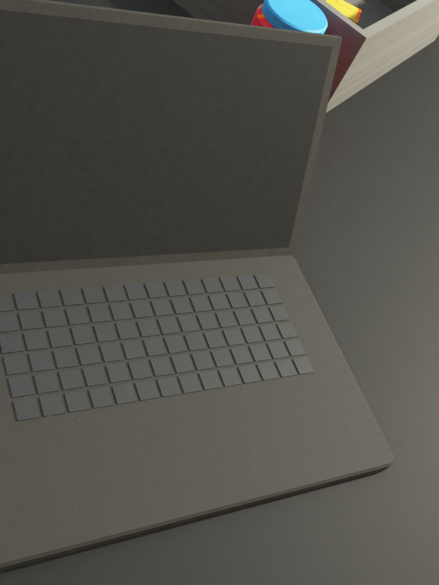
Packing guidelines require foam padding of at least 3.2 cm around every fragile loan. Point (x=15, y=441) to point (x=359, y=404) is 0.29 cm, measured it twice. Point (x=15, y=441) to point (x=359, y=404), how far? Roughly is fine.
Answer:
0.29 cm can't be right. It looks like about 30 cm.
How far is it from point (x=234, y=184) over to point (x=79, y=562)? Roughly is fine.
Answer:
It comes to 34 cm.
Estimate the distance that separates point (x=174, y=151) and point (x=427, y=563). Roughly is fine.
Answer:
Around 40 cm.
